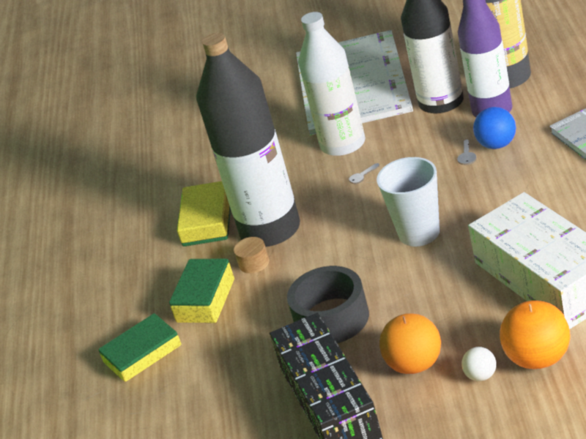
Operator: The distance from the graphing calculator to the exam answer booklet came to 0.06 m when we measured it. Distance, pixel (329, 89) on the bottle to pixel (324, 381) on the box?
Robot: 0.54 m
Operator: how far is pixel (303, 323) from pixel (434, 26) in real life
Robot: 0.54 m
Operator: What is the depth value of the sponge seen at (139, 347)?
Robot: 1.85 m
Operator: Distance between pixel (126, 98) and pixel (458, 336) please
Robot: 0.85 m
